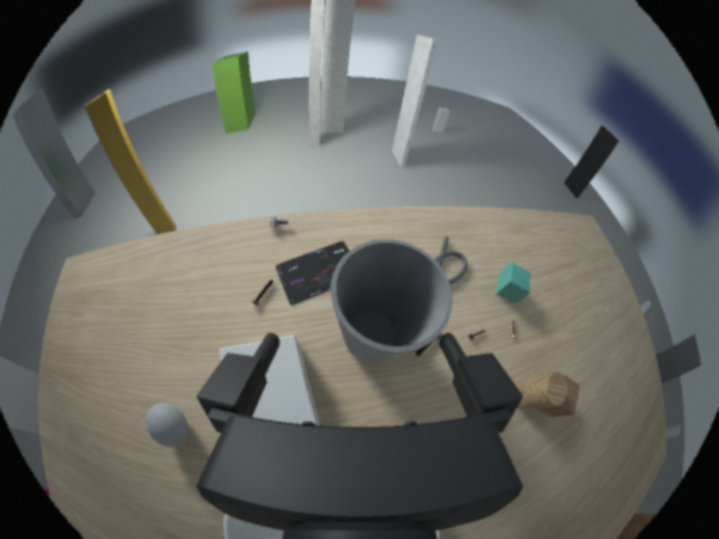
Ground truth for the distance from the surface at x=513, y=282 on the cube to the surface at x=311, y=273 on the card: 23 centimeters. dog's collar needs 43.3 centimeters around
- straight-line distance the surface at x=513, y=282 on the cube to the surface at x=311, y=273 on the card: 23 centimeters
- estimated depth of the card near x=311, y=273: 25.4 centimeters
